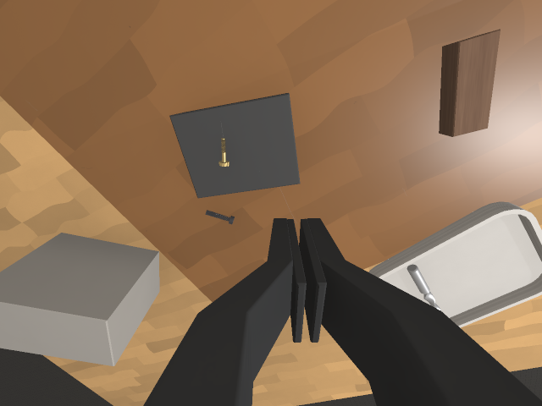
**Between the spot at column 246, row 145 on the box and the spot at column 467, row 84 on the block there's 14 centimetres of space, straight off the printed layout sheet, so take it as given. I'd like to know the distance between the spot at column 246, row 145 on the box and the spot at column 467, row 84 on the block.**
14 centimetres

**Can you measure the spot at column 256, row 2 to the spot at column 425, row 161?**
16 centimetres

